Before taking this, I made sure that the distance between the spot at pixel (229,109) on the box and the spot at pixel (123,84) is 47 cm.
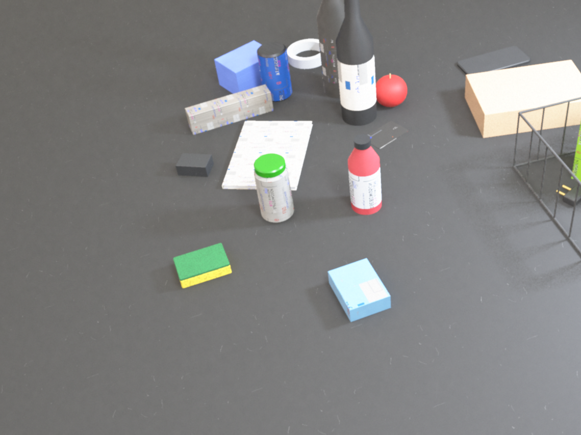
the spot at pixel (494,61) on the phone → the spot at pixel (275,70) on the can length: 66.8 cm
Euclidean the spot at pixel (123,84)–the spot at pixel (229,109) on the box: 47 cm
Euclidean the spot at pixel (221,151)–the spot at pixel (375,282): 70 cm
